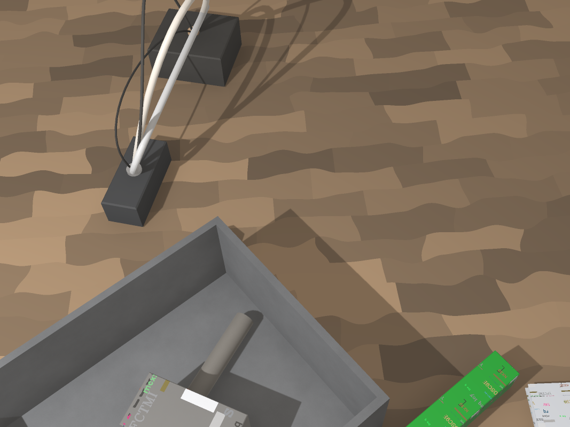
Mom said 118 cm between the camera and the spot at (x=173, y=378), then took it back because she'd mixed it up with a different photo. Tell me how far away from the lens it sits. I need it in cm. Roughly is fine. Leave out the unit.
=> 81
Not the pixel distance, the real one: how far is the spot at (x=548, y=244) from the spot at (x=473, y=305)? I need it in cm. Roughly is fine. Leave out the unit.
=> 15
